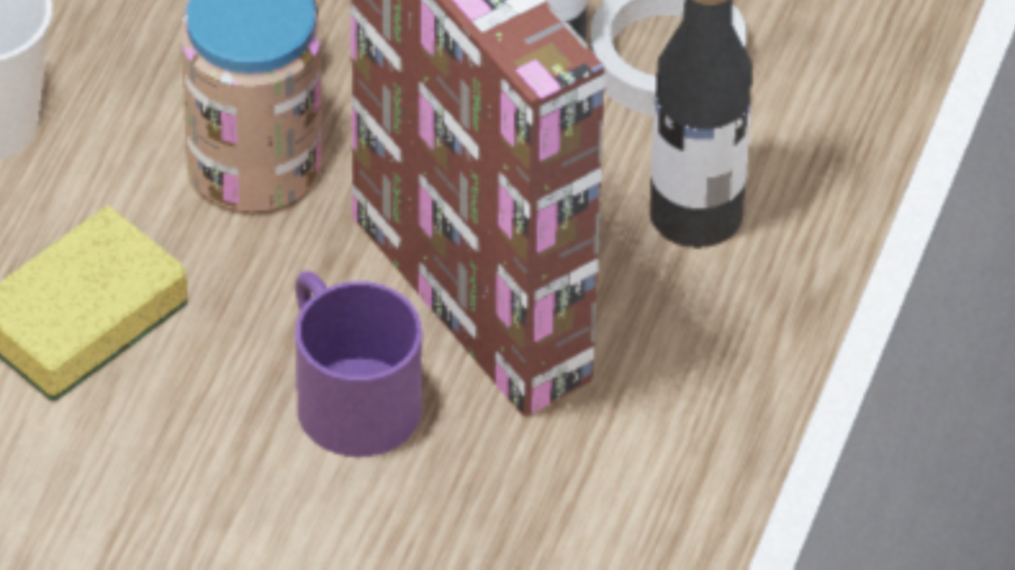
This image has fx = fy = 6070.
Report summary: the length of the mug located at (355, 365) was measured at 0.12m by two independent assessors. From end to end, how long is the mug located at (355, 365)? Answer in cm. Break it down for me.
True span = 12.0 cm, as given
No estimate is needed, so the answer is 12.0 cm.
